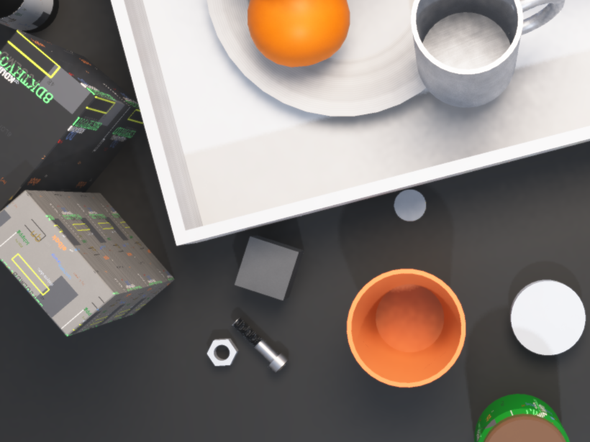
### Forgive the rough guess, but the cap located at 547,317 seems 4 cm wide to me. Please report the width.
5.5 cm

